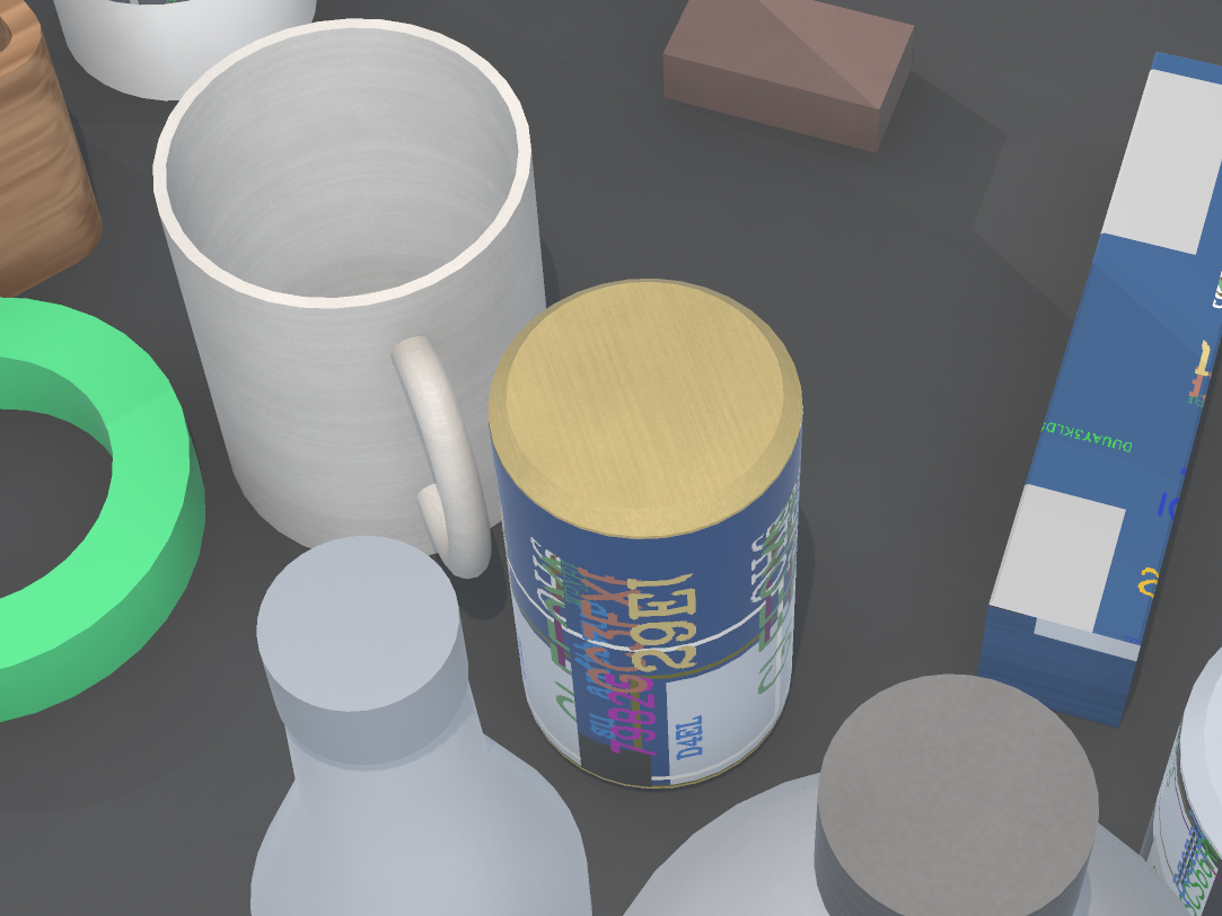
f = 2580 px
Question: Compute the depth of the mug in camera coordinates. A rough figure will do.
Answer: about 67 cm

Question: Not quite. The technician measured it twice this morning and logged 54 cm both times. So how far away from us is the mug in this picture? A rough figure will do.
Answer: 54 cm

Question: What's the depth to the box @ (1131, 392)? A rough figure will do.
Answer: about 51 cm

